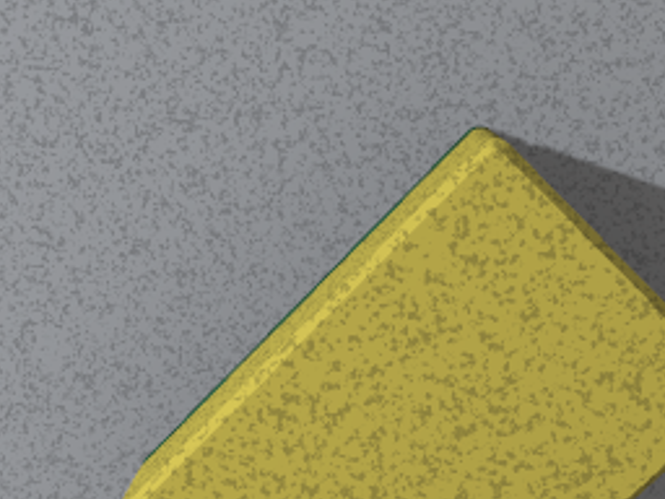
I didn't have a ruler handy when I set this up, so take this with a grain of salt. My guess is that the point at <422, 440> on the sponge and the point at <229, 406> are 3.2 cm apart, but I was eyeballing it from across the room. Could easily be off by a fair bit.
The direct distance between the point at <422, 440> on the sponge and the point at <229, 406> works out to 3.9 cm.
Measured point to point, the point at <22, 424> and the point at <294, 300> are 7.2 cm apart.
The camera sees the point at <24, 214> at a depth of 27.1 cm.
